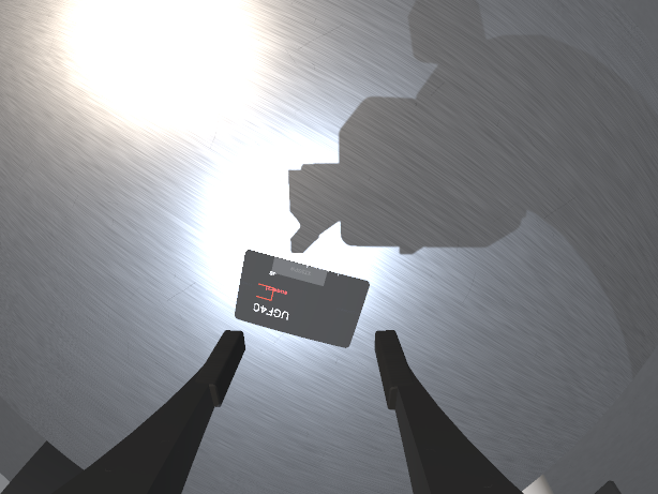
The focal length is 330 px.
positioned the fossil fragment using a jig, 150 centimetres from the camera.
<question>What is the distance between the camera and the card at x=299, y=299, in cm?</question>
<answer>It's roughly 22.2 centimetres from the lens.</answer>
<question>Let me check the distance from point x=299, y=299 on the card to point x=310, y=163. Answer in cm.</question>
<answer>My estimate is 9.1 centimetres.</answer>
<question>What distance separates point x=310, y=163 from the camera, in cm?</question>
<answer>That's 20 centimetres.</answer>
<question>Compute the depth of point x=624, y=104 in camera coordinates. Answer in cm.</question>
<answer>Looks like 17 centimetres.</answer>
